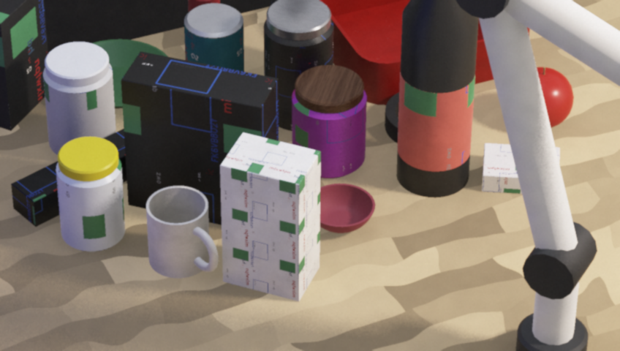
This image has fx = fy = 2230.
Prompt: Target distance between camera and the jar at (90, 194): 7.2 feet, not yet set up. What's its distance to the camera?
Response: I'd estimate 8.3 feet.

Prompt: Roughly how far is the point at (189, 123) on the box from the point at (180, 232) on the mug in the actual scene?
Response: approx 0.4 feet

